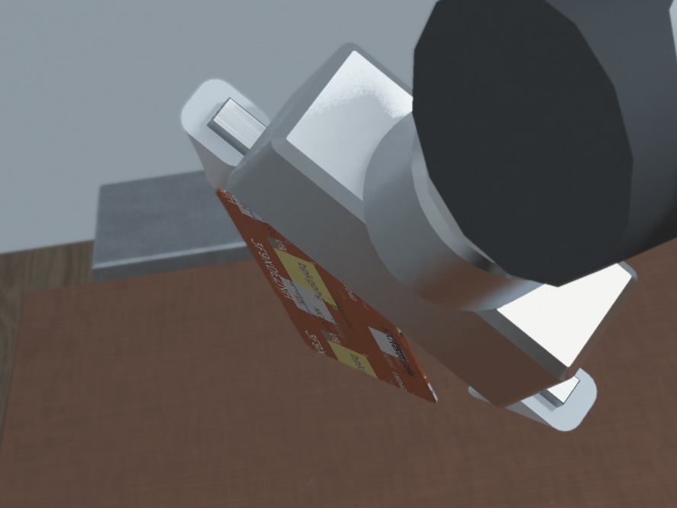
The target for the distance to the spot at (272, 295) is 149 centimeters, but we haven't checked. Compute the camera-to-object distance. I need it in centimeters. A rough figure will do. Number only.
160
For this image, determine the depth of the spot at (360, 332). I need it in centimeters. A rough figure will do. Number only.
78
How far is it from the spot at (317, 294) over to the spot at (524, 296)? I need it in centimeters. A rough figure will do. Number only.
13
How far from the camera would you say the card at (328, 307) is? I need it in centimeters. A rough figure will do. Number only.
77
